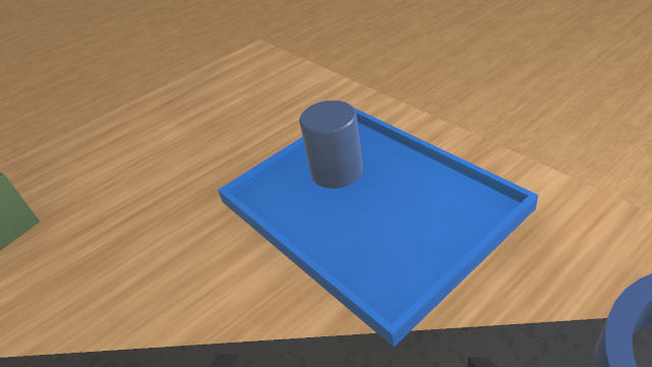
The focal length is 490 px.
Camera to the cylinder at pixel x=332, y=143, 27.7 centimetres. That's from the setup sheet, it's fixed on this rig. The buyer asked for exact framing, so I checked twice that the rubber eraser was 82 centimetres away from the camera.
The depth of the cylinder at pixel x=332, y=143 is 27.7 centimetres.
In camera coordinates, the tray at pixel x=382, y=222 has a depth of 27.4 centimetres.
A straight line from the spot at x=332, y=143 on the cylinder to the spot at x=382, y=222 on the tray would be 5.2 centimetres long.
